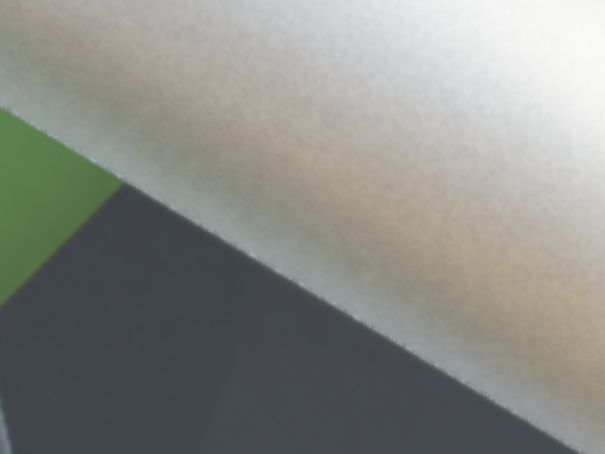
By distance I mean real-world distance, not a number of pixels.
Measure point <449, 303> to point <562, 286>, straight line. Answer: approximately 0.4 inches
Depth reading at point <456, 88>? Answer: approximately 4.4 inches
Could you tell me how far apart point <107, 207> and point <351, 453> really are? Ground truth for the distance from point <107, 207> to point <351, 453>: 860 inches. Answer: I think there's been a mix-up: it looks like 5.1 inches, not 860 inches.
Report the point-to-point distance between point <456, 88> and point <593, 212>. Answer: approximately 0.5 inches
